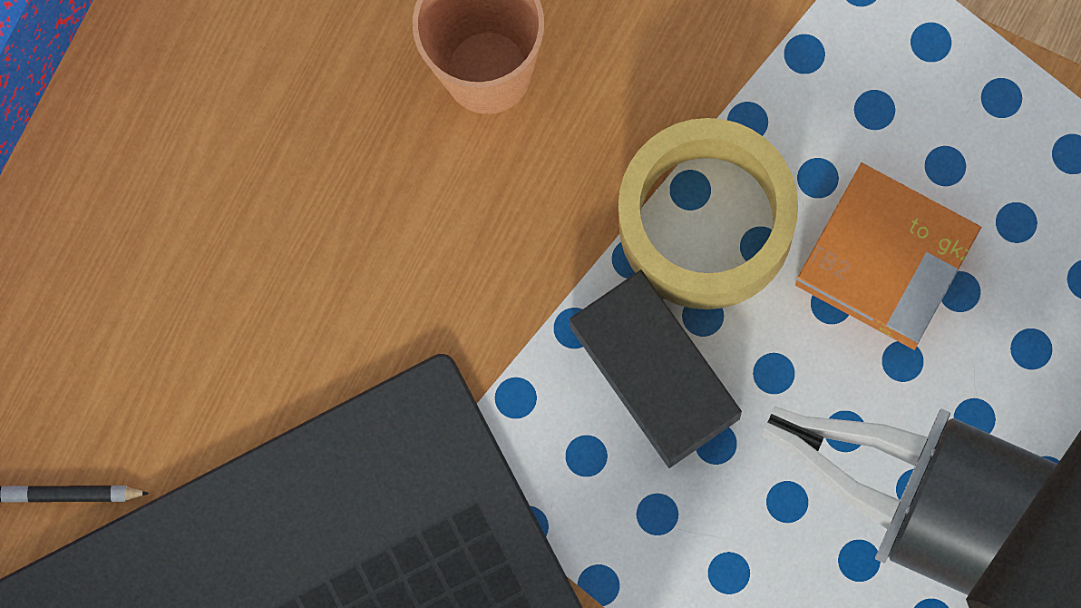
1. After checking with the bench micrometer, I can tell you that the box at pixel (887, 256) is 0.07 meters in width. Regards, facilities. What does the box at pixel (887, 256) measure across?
0.07 meters
